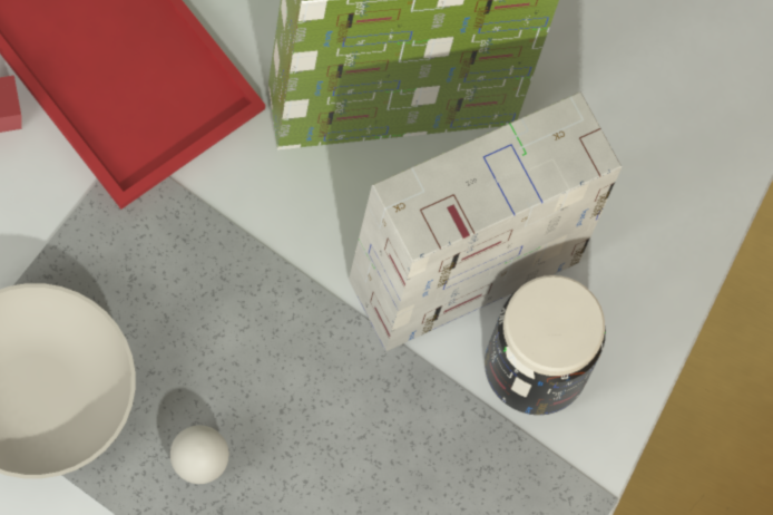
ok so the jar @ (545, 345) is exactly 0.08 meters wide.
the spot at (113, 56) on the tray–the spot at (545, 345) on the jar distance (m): 0.44
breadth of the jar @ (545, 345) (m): 0.08
